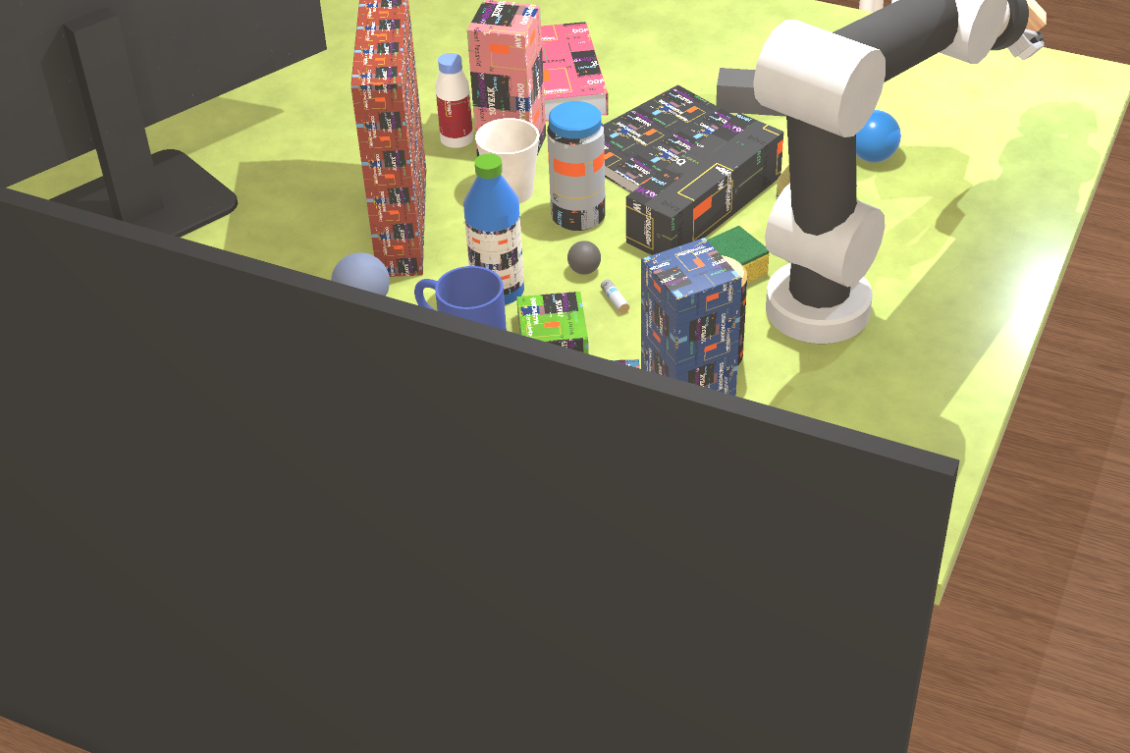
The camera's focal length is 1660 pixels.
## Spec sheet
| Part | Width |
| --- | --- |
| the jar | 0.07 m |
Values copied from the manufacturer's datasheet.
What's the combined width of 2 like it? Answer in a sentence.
Going by the figure you gave, it's 0.14 m.

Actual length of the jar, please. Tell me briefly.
0.17 m end to end.

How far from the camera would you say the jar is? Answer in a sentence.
It's 2.1 m away.

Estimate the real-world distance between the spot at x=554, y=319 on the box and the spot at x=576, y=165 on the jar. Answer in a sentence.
It comes to 0.22 m.

